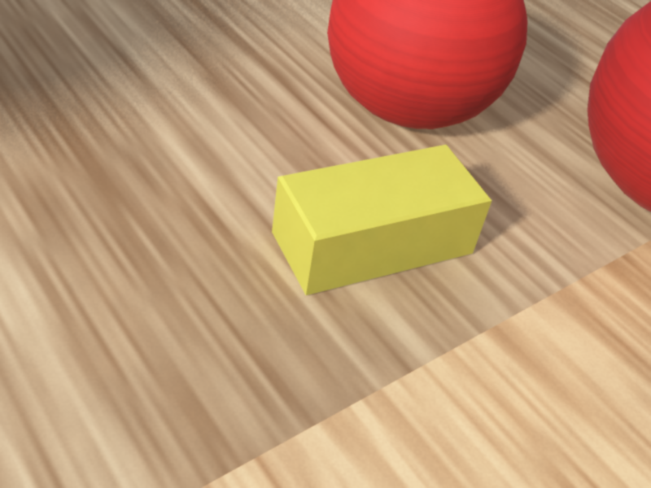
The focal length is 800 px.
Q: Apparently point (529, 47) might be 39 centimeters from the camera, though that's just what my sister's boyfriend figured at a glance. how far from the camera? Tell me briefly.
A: Roughly 33 centimeters.
